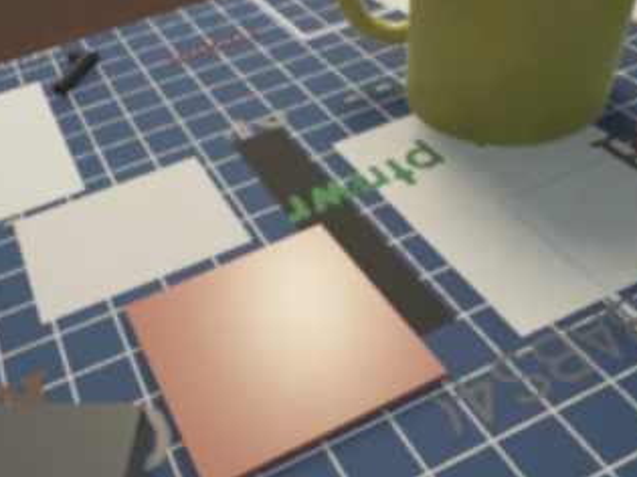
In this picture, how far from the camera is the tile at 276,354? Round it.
20 cm

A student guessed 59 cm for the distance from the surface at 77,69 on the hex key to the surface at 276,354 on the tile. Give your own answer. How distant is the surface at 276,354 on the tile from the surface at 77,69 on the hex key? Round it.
22 cm

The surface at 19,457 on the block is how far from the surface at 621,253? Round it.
20 cm

